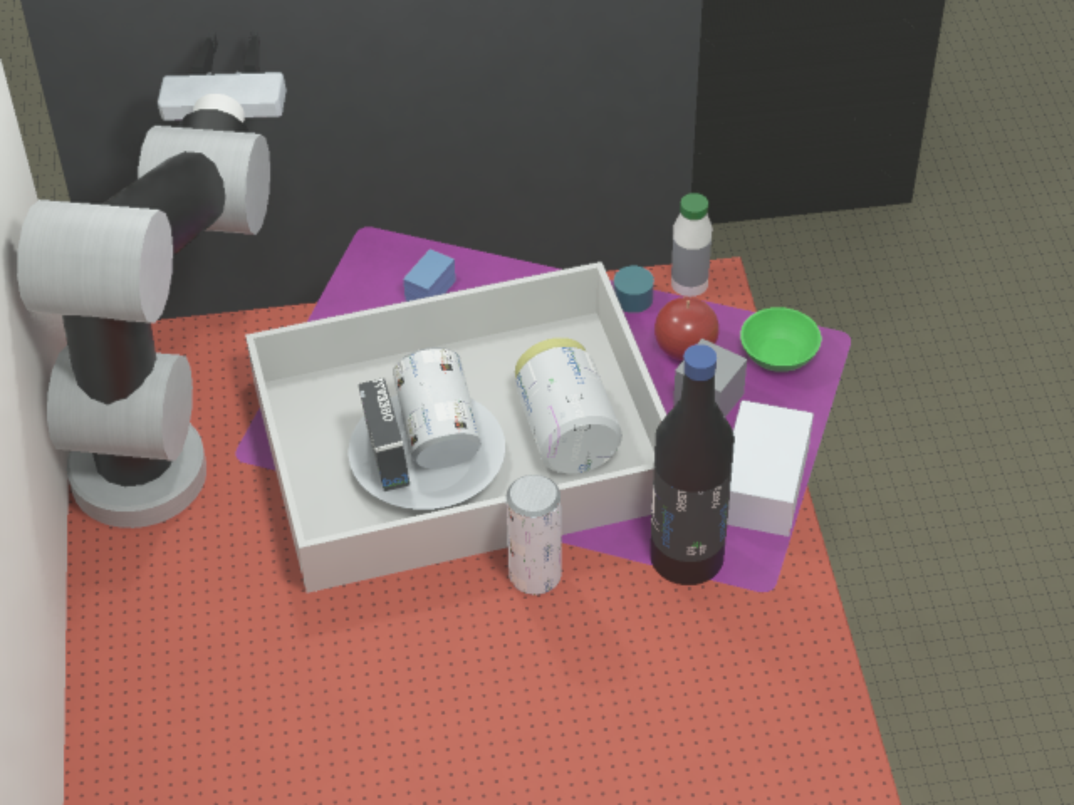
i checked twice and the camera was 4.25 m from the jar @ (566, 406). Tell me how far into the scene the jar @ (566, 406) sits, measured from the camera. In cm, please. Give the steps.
Depth = 425.0 cm (given)
Answer: 425.0 cm
